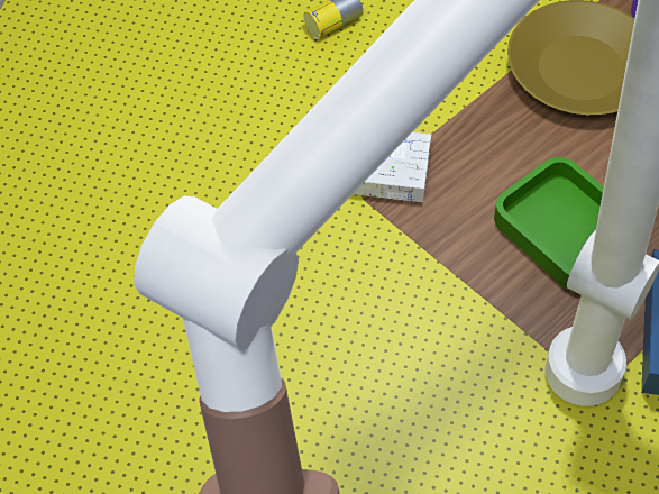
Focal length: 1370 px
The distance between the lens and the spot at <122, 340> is 53.1 inches.
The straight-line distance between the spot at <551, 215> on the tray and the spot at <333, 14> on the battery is 13.7 inches.
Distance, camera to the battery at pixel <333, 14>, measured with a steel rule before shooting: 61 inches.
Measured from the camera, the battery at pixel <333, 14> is 61 inches away.
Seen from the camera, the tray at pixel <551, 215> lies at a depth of 56 inches.
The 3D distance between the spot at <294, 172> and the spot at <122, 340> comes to 28.6 inches.
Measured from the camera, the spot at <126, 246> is 55.4 inches away.
